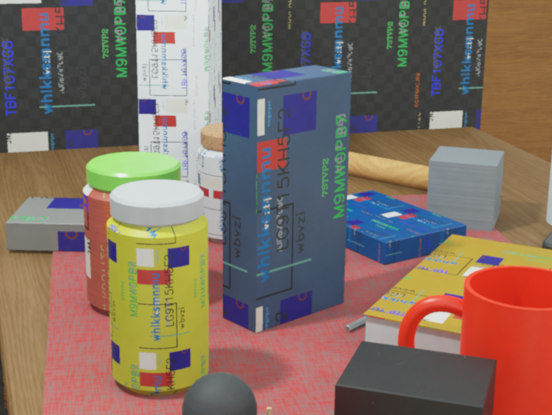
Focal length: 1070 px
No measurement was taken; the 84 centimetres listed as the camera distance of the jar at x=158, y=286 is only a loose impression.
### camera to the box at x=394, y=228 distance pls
roughly 93.9 centimetres

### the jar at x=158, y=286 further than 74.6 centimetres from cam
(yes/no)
no

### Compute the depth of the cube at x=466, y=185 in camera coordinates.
roughly 99.8 centimetres

